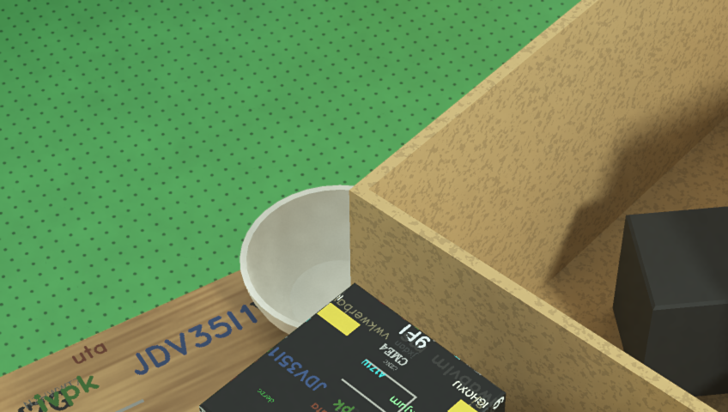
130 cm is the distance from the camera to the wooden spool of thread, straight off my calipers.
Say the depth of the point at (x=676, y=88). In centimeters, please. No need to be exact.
90 cm
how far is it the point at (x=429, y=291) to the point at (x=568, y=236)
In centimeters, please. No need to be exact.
19 cm
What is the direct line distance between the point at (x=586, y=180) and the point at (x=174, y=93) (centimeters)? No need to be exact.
122 cm
